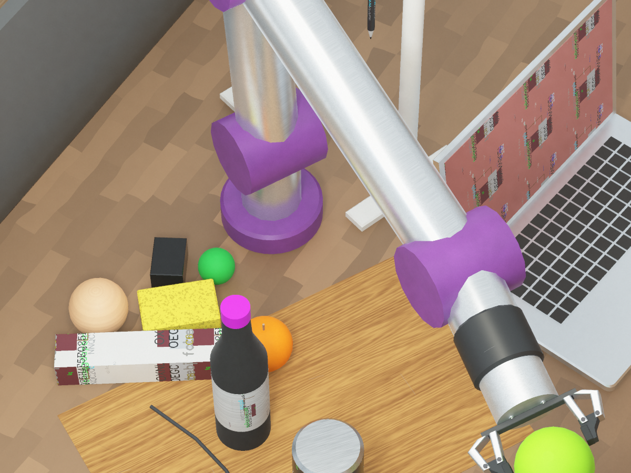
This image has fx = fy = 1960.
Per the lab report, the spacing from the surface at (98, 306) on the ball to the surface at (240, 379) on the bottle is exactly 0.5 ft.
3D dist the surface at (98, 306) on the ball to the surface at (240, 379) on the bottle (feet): 0.5
